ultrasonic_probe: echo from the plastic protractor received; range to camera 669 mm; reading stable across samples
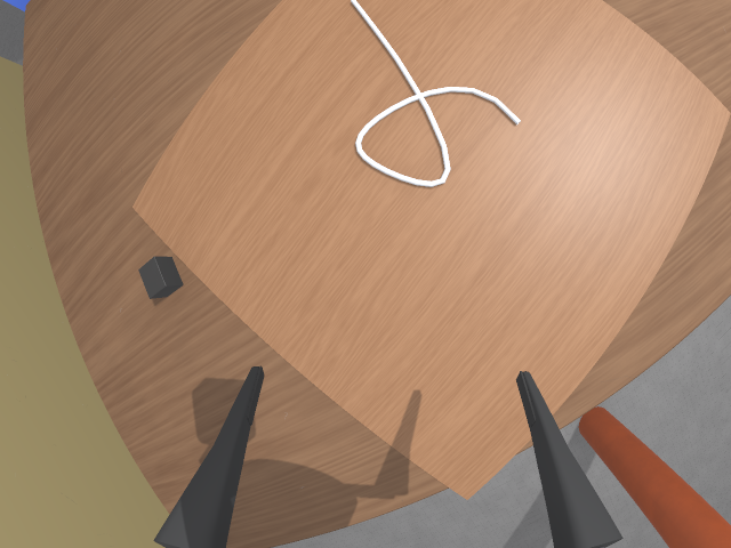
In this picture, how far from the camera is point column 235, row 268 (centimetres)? 25.4
